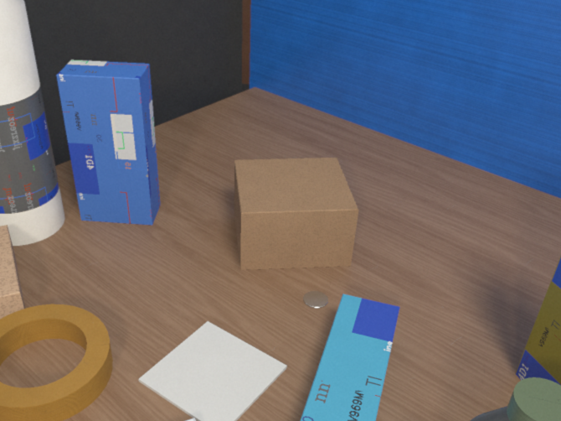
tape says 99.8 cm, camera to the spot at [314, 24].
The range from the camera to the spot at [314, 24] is 99.8 cm.
